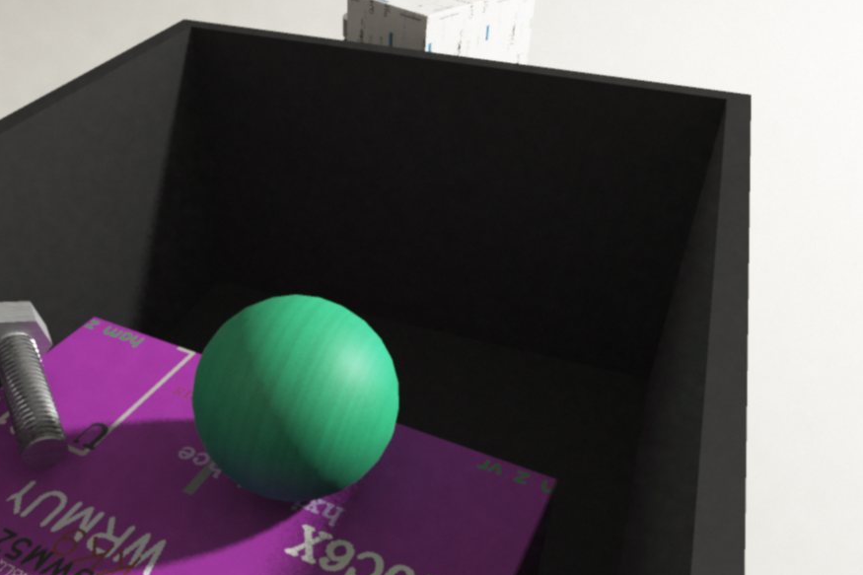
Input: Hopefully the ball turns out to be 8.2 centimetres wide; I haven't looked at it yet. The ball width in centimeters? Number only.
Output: 6.3
